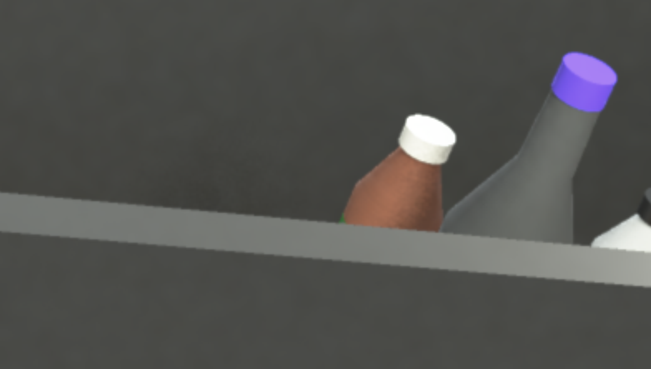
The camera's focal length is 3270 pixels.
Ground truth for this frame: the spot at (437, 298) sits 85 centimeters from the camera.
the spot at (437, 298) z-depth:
85 centimeters
